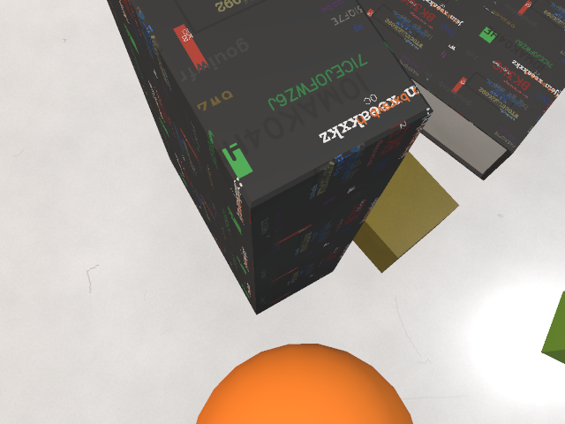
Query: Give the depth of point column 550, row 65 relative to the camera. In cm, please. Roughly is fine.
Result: Roughly 27 centimetres from the viewpoint.
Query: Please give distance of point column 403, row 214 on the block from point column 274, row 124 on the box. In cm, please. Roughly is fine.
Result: Roughly 15 centimetres.
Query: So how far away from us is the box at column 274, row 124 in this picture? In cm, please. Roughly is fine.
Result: It's about 11 centimetres away.
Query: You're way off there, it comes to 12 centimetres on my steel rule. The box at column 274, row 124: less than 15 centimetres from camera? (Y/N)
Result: Y
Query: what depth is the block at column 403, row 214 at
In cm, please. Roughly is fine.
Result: 26 centimetres.
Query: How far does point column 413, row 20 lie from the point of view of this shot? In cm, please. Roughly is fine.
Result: 29 centimetres from the camera.
